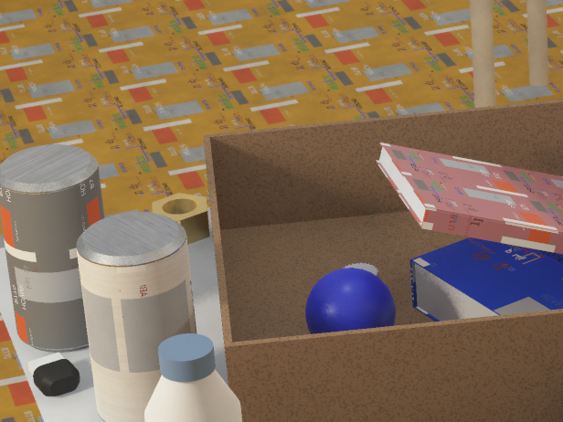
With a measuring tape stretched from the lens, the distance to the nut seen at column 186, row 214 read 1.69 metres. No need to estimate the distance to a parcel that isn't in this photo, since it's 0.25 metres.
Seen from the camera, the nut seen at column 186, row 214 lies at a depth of 1.69 metres.
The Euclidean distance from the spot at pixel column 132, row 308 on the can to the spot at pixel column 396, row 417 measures 0.17 metres.
